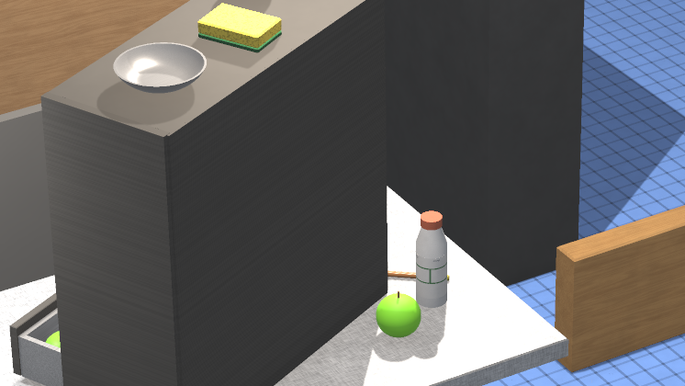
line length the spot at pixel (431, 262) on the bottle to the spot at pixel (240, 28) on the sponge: 0.5 m
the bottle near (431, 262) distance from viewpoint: 4.26 m
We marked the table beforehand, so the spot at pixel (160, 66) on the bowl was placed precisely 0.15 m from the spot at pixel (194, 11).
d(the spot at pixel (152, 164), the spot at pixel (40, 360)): 0.41 m
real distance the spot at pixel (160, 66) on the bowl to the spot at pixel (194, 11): 0.15 m
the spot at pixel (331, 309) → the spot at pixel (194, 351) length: 0.3 m
